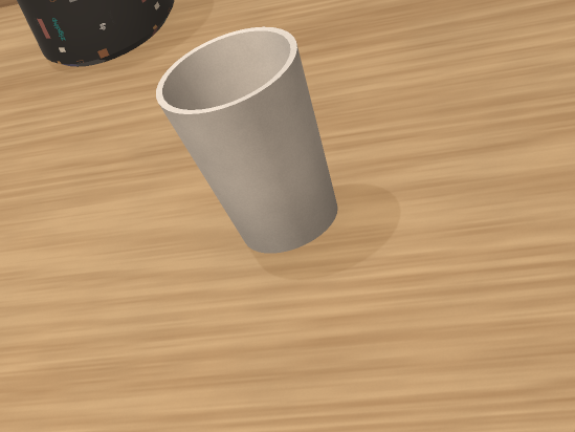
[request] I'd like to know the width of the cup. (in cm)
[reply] 6cm.
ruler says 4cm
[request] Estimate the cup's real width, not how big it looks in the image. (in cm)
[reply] 4cm.
